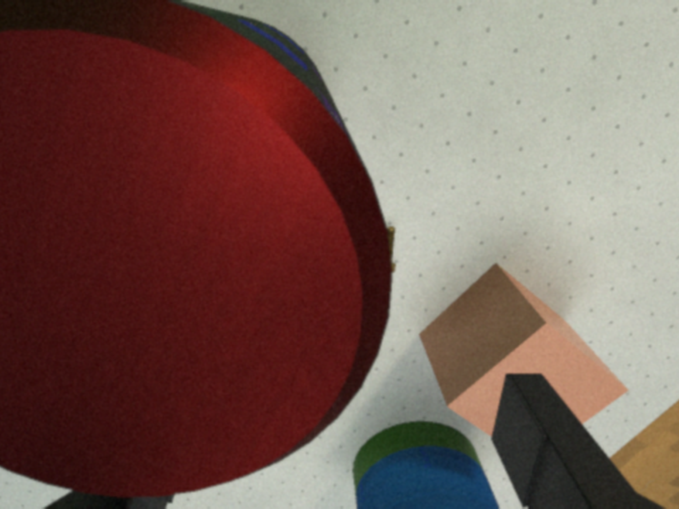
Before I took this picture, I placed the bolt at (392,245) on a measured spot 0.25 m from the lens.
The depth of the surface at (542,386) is 0.156 m.
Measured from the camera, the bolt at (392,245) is 0.25 m away.
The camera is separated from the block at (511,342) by 0.221 m.
